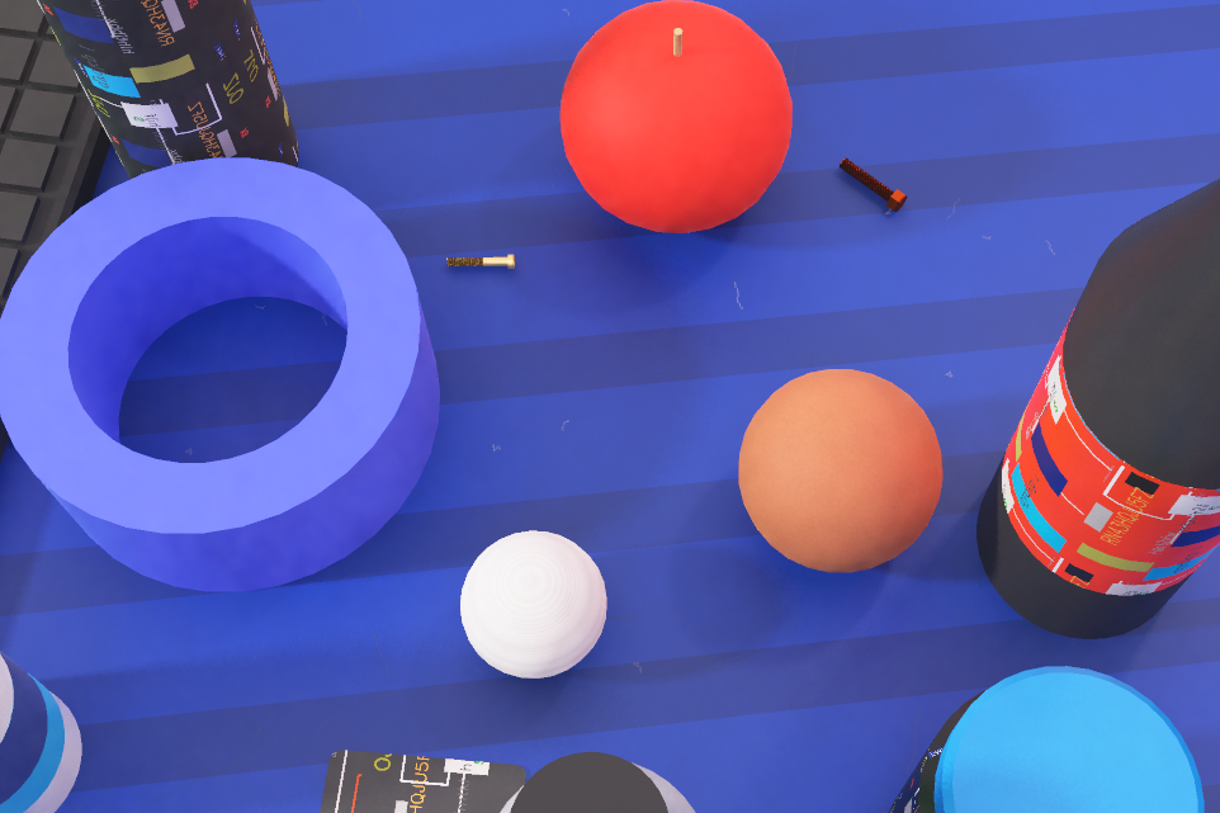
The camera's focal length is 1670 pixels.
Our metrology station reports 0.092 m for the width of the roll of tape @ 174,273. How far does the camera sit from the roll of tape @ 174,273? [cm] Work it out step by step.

Physical size: about 9.2 cm, as given
Endpoints: (67, 511), (387, 230)
Size in pixels = sqrt((387 - 67)^2 + (511 - 230)^2) = 426 px
Distance = focal length * physical size / size in pixels = 1670 * 9.2 / 426 = 36.1 cm
